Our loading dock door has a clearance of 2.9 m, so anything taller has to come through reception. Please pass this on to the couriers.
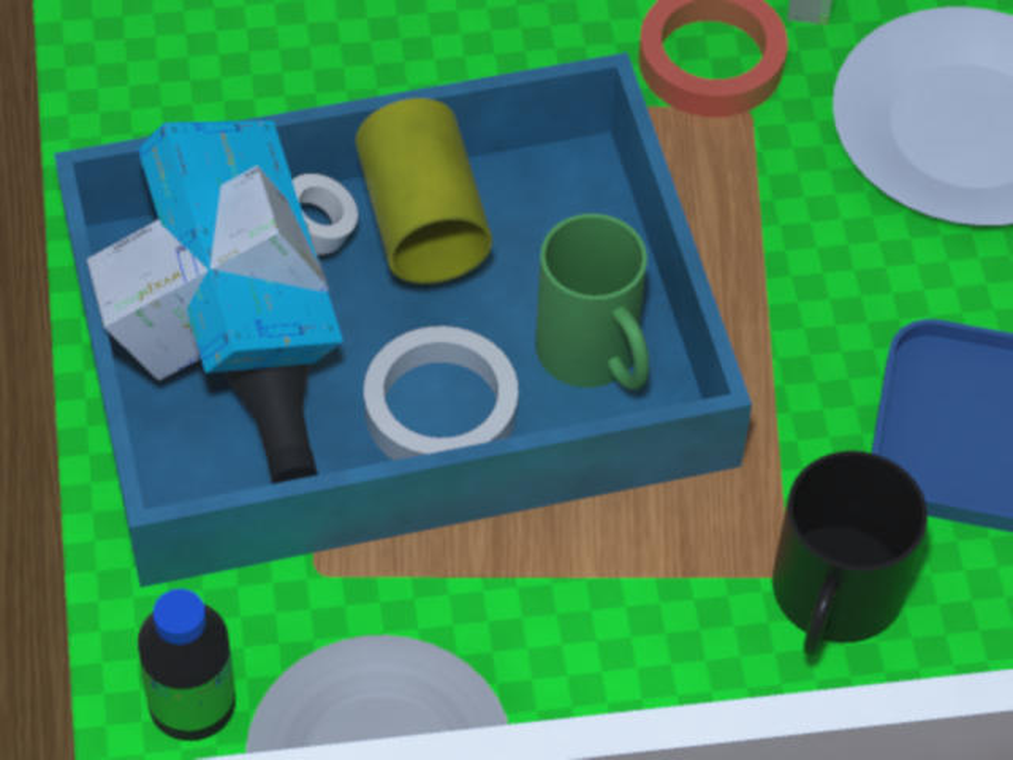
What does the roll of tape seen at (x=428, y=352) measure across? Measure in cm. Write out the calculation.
Depth ≈ 184.2 cm
Edge pixels: (364, 403), (513, 373)
Size in the image = √((513 - 364)² + (403 - 373)²) = 152 px
Focal length ≈ 2800 px
Real size = depth × size in the image / focal length = 184.2 × 152 / 2800 = 10.0 cm
